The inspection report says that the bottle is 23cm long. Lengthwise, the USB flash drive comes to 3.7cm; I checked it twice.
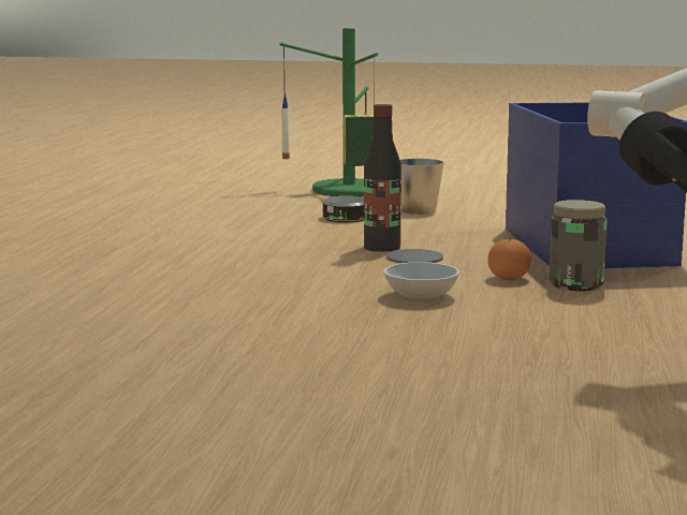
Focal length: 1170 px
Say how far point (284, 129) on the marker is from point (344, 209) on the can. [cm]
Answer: It comes to 35cm.
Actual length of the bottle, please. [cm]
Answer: The stated value is 23cm.
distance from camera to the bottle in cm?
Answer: Depth: 182cm.
